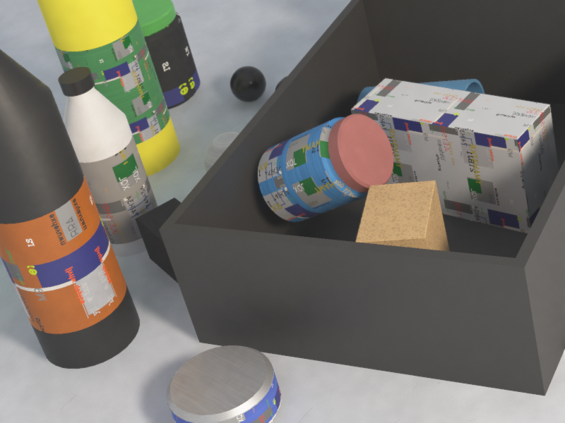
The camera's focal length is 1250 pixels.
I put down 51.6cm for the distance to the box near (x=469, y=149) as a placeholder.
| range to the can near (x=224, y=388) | 94.7cm |
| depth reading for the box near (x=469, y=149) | 105.2cm |
